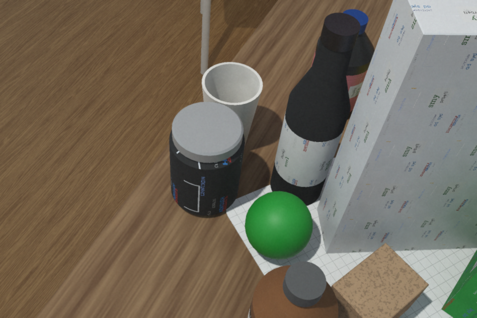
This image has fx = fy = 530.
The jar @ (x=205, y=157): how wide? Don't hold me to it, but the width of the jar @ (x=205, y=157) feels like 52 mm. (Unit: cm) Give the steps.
Distance ≈ 52.5 cm
Edges: (170, 158), (242, 158)
Size in the image = 242 - 170 = 72 px
Physical size = distance · size in the image / focal length = 52.5 · 72 / 530 = 7.1 cm
